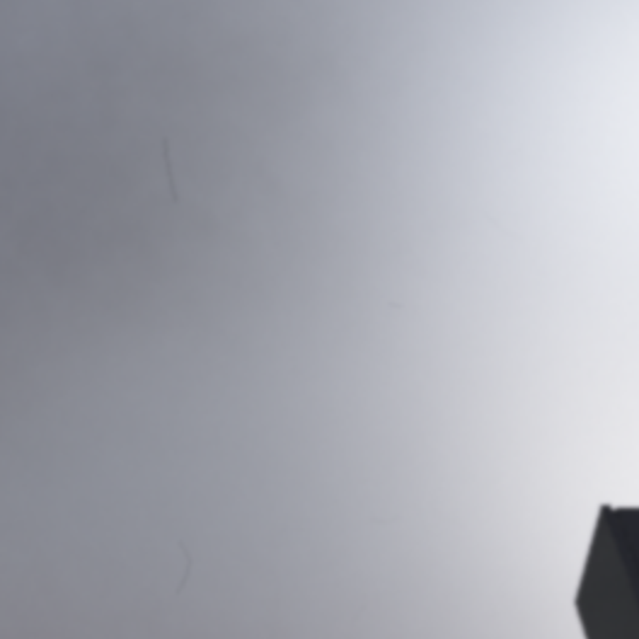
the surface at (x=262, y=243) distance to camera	210 mm.
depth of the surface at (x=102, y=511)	232 mm.
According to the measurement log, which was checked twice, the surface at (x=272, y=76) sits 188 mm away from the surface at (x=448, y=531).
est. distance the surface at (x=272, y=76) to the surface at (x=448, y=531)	188 mm.
